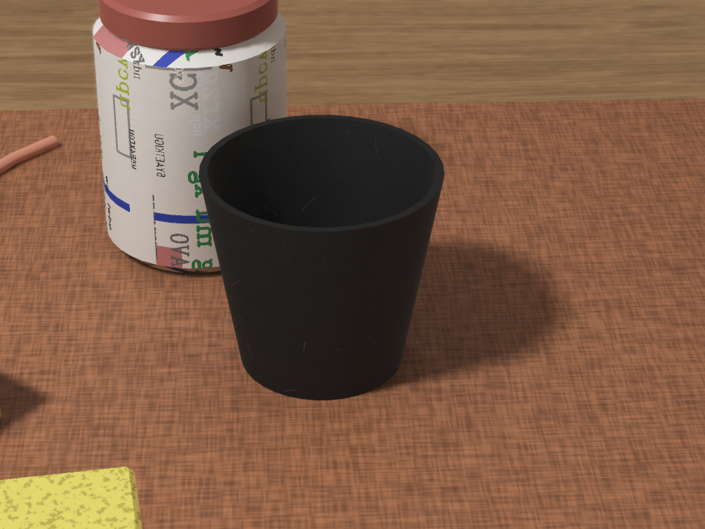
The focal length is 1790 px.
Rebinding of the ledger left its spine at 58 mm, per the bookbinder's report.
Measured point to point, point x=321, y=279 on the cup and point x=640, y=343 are 150 mm apart.
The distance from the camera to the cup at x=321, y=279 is 642 mm.
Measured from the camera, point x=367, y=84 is 2454 mm away.
